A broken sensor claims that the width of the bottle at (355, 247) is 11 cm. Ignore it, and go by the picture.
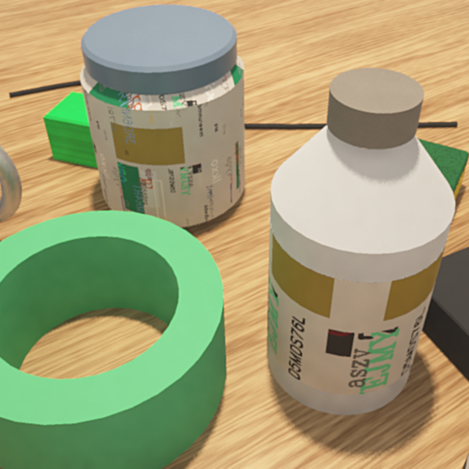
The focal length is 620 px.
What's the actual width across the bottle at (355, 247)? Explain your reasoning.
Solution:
Depth: about 22.0 cm
Edge pixels: (269, 217), (439, 262)
Apparent size = sqrt((439 - 269)^2 + (262 - 217)^2) = 176 px
Actual size = depth * apparent size / focal length = 22.0 * 176 / 620 = 6.2 cm
